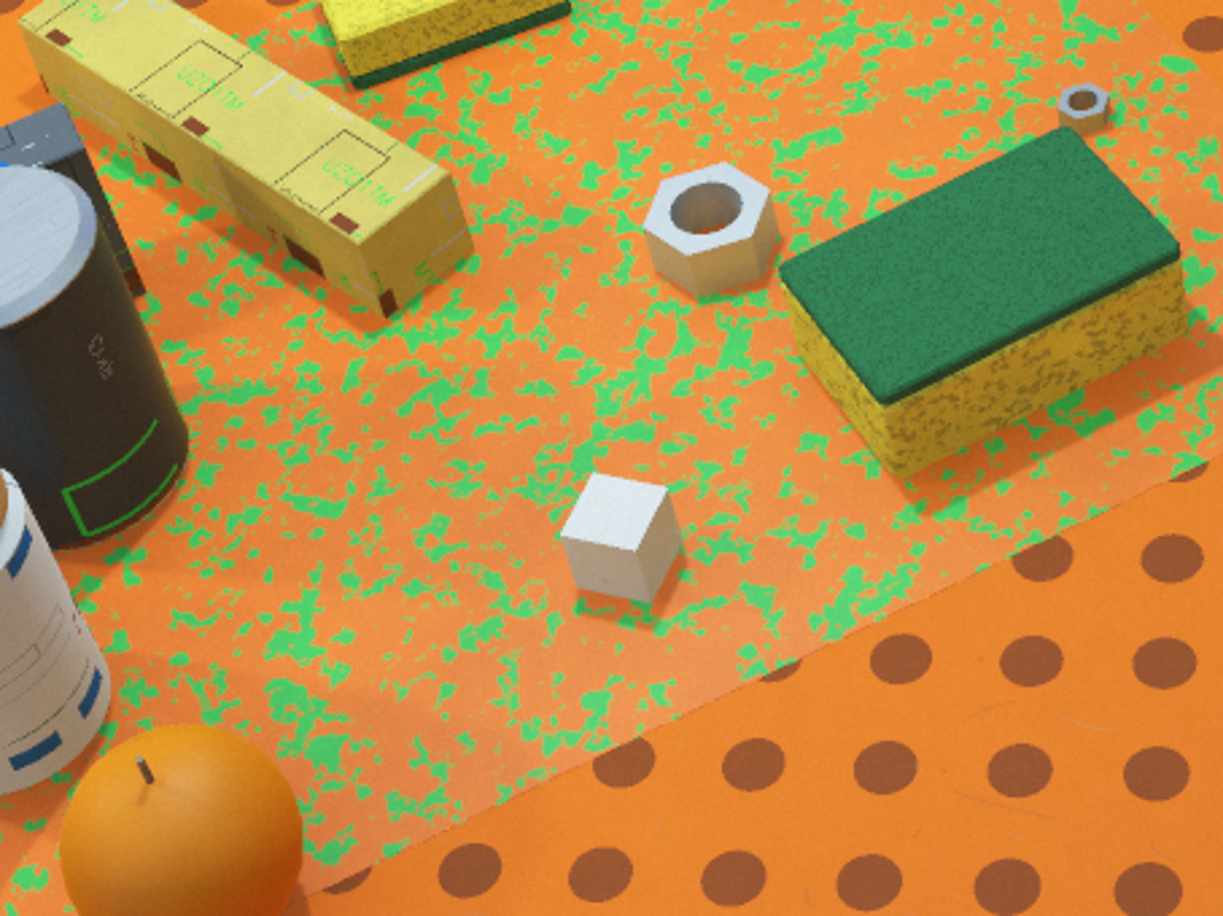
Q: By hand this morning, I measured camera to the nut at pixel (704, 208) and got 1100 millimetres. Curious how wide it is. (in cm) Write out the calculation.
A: Distance = 110.0 cm (given)
Edges: (650, 247), (775, 211)
Apparent size = √((775 − 650)² + (247 − 211)²) = 130 px
Focal length ≈ 3280 px
Actual size = distance × apparent size ÷ focal length = 110.0 × 130 ÷ 3280 = 4.4 cm
